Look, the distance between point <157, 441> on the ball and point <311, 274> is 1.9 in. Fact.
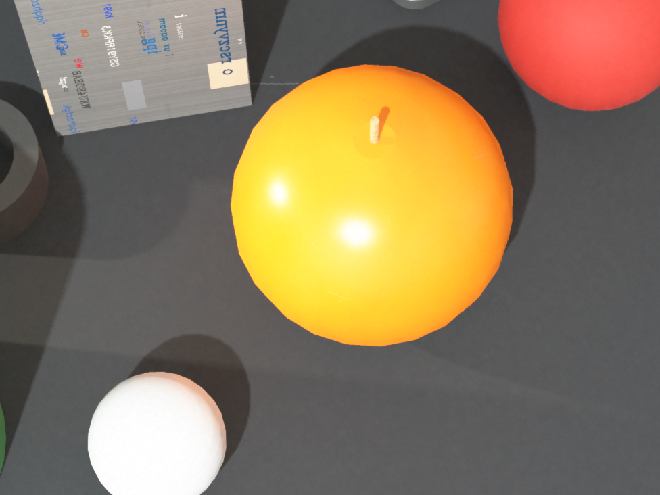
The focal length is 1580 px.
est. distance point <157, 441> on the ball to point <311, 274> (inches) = 1.9
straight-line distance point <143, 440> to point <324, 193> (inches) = 2.6
